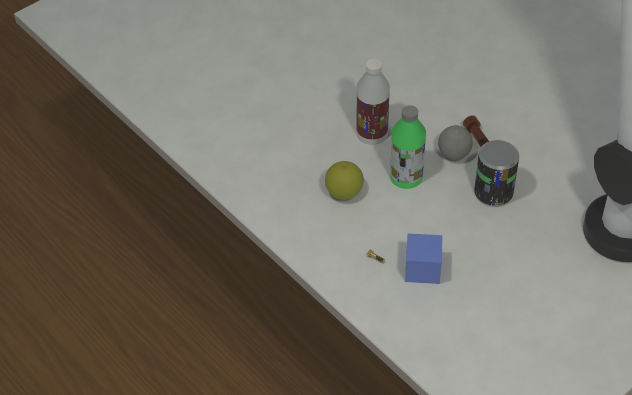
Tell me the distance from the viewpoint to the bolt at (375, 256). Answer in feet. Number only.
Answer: 7.1
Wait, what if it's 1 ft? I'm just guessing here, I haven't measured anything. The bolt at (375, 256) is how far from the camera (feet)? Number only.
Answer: 7.1
